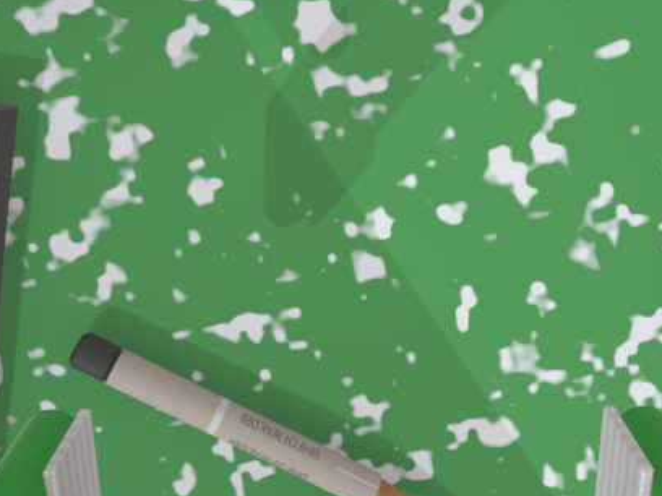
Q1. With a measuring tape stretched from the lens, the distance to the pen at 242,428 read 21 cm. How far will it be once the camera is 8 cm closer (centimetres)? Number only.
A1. 13

